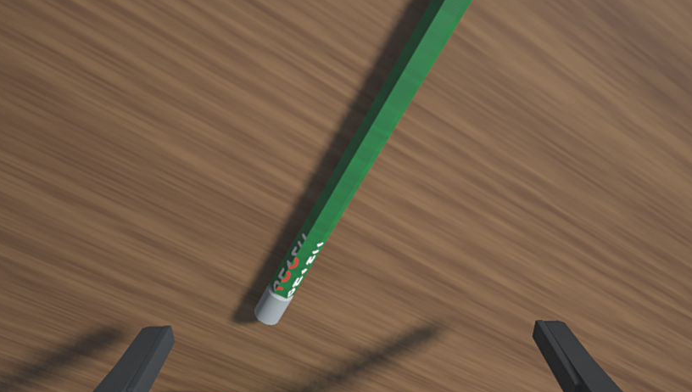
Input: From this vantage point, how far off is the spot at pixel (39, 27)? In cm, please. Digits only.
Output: 10.5
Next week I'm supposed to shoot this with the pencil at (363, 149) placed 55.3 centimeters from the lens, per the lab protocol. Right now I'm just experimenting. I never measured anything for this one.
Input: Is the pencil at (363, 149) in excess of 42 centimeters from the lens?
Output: No.
